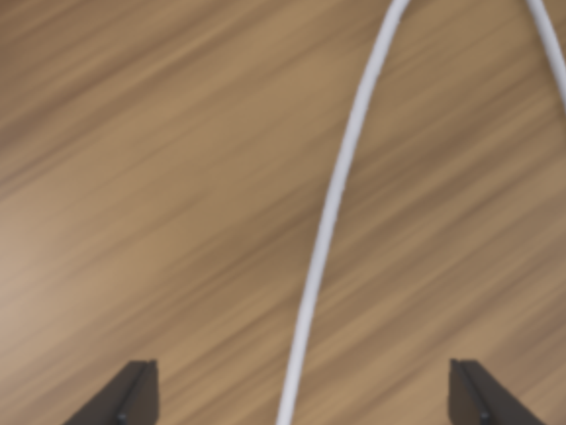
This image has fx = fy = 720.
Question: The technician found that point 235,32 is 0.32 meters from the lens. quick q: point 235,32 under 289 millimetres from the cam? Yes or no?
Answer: No

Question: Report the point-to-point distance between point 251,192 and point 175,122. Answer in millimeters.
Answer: 45

